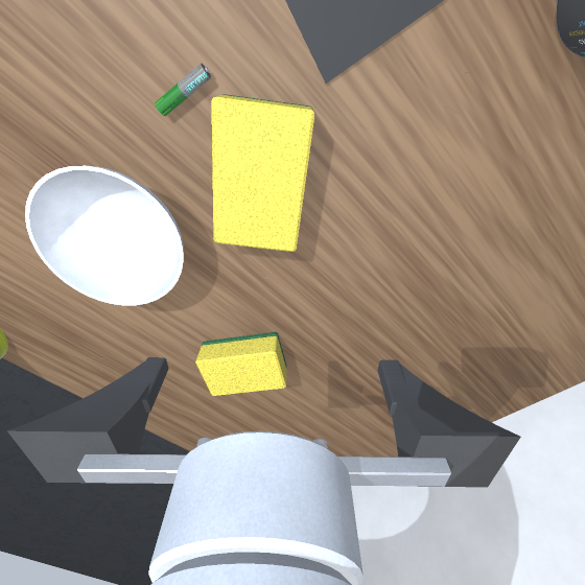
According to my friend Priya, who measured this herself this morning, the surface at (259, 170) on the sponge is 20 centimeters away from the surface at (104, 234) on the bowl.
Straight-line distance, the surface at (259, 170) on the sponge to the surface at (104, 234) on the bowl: 20 centimeters.
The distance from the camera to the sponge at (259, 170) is 30 centimeters.
